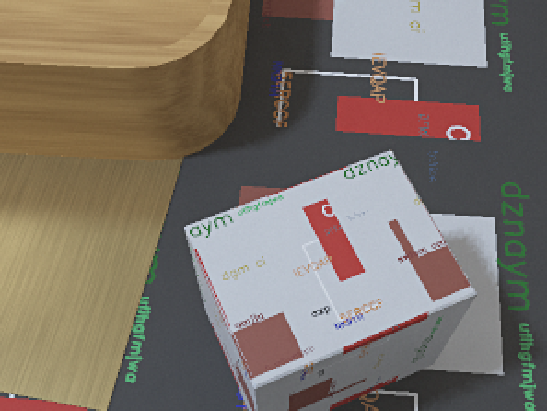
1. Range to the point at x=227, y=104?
0.322 metres
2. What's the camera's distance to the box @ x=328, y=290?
0.216 metres
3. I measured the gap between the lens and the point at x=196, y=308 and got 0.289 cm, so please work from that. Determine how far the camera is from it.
0.289 cm can't be right. It looks like about 0.289 metres.
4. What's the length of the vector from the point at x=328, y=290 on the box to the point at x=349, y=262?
0.011 metres
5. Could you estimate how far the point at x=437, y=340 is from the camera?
0.244 metres
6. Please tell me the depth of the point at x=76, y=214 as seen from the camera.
0.312 metres
